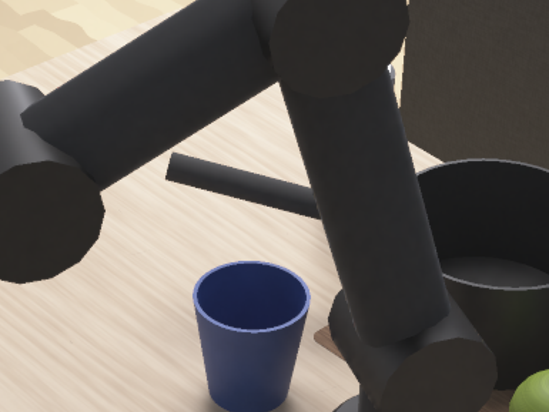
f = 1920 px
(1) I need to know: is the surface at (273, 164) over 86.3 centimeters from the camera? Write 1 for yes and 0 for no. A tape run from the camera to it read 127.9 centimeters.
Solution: 1
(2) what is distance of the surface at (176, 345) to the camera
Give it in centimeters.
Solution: 111.9 centimeters
